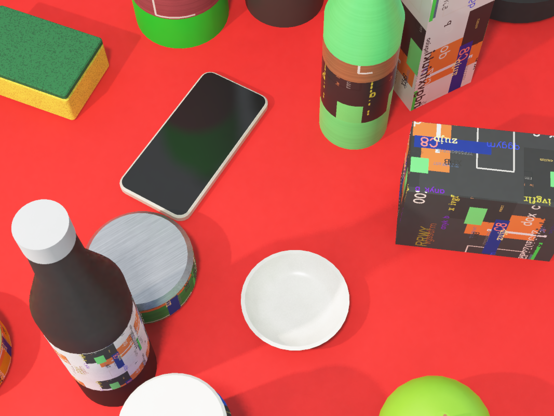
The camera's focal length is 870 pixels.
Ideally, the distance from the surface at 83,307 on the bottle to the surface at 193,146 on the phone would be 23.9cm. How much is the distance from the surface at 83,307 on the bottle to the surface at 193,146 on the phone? The distance is about 26.5cm.
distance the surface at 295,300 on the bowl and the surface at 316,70 Around 22.8cm.
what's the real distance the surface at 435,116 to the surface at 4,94 Roughly 38.3cm.
